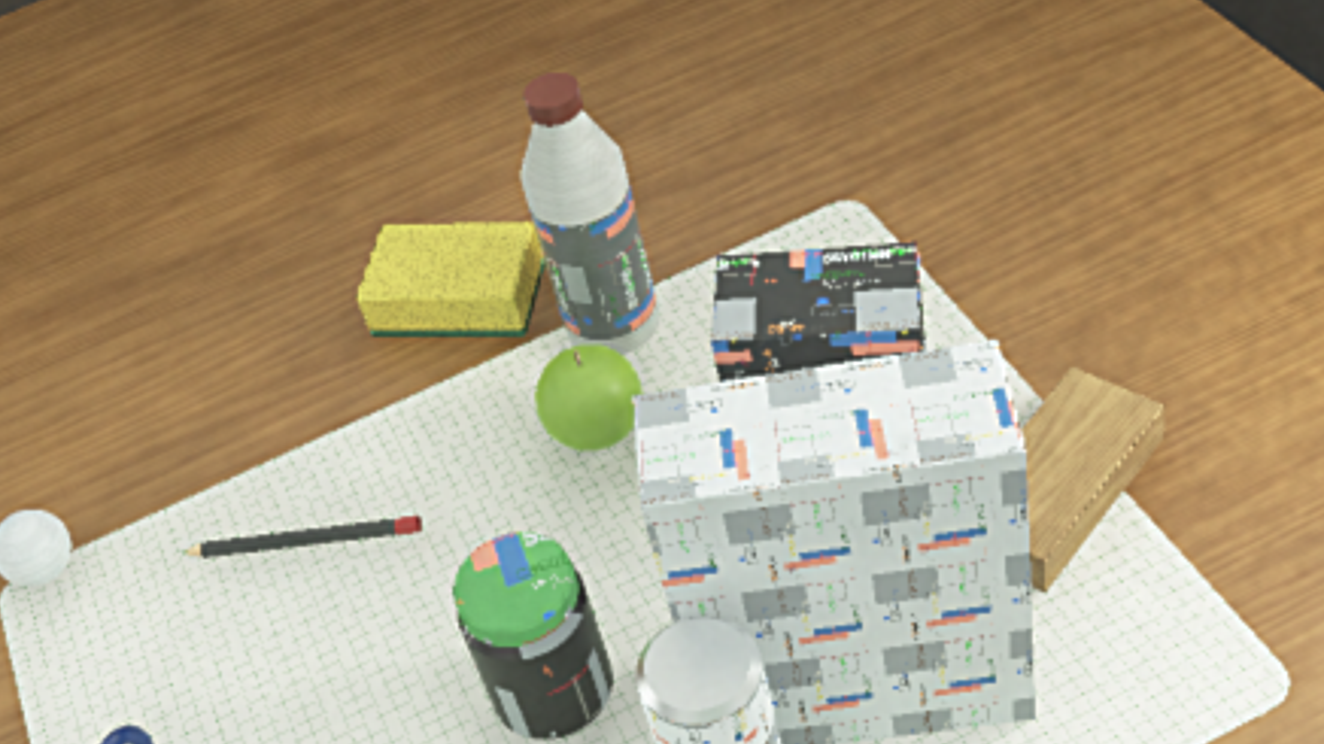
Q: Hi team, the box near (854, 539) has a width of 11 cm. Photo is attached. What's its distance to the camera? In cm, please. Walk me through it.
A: Actual size: about 11.0 cm (from the question)
Endpoints: (662, 583), (1028, 527)
Apparent size = sqrt((1028 - 662)^2 + (583 - 527)^2) = 370 px
Focal length: about 1800 px
Depth = focal length * actual size / apparent size = 1800 * 11.0 / 370 = 53.5 cm
